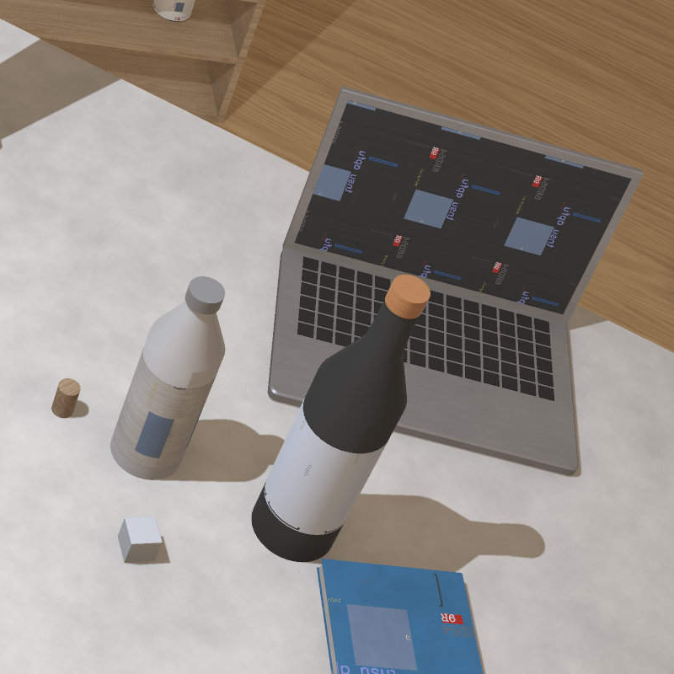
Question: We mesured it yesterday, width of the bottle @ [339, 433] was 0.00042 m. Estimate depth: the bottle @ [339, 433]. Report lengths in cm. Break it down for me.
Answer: 0.00042 m can't be right, so I'll go by the picture.
True size ≈ 7.3 cm
Edges: (306, 396), (389, 437)
Size in pixels = √((389 − 306)² + (437 − 396)²) = 93 px
Focal length ≈ 1710 px
Depth = focal length × true size ÷ size in pixels = 1710 × 7.3 ÷ 93 = 134.2 cm
